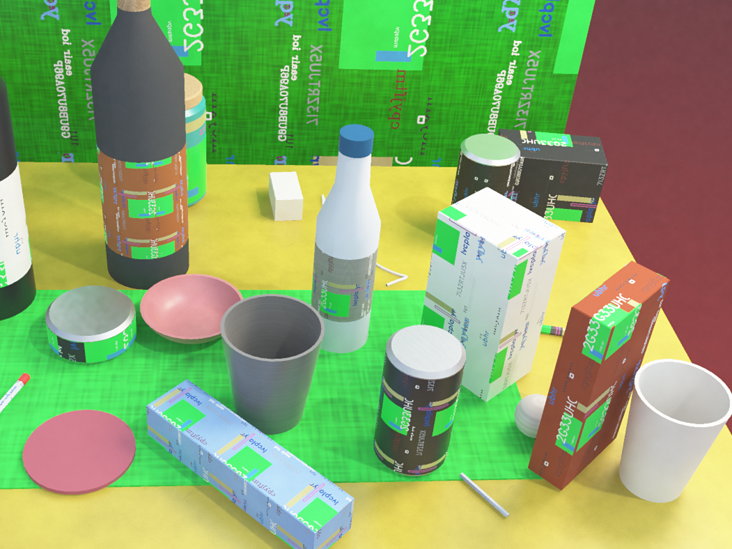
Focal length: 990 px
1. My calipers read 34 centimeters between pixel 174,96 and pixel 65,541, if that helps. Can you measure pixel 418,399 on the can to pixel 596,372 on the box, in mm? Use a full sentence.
Taking depth into account, pixel 418,399 on the can and pixel 596,372 on the box are 117 millimetres apart.
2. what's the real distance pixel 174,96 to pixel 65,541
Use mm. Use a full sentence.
Measured in 3D, the distance from pixel 174,96 to pixel 65,541 is 340 millimetres.
